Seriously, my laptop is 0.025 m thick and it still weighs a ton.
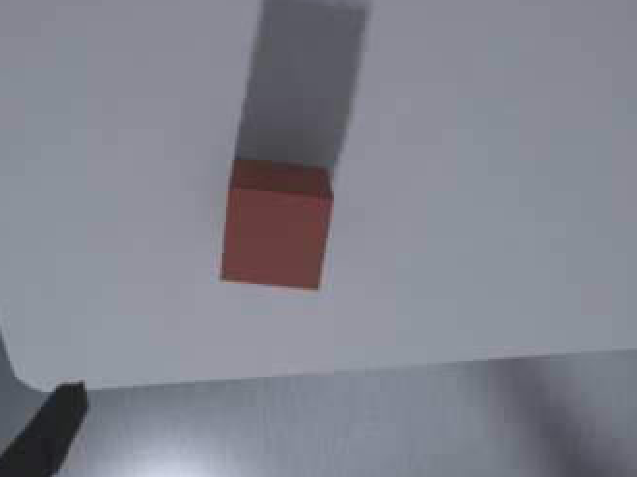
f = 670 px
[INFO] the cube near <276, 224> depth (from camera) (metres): 0.2
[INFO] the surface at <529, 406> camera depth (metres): 0.28
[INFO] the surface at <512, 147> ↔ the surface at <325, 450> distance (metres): 0.14
